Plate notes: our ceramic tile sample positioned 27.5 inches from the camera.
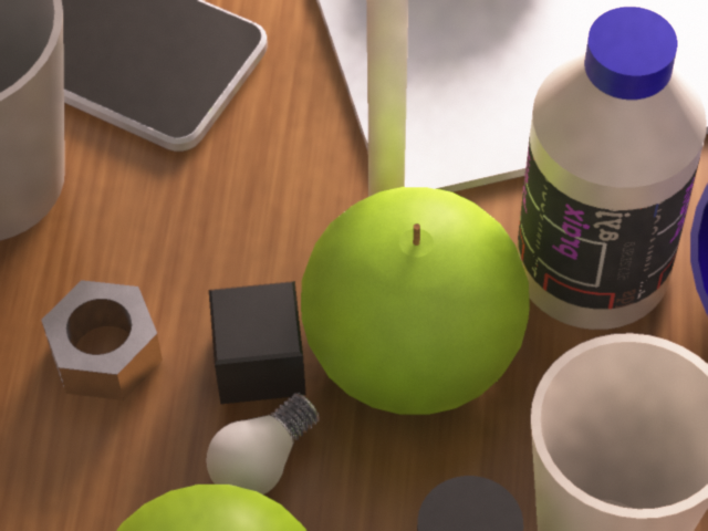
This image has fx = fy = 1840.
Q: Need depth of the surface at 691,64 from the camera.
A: 30.4 inches
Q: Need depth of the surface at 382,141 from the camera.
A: 27.3 inches
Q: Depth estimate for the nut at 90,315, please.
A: 27.7 inches
